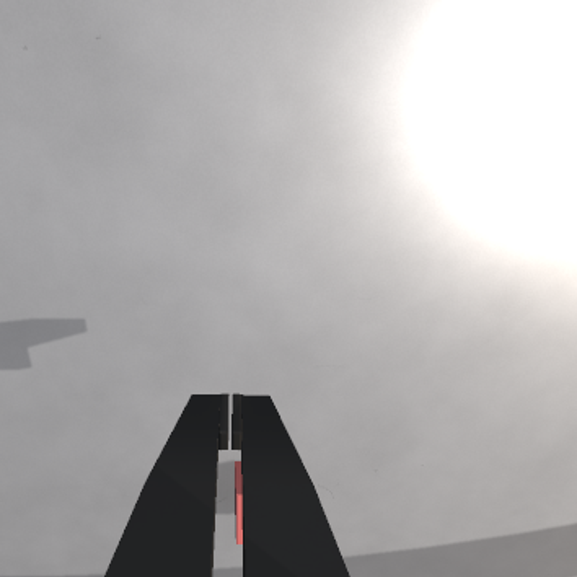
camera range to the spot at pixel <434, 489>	23.7 cm
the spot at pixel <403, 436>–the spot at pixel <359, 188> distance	13 cm
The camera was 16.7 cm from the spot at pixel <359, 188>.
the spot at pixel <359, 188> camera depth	16.7 cm
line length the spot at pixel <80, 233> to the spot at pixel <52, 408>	9 cm
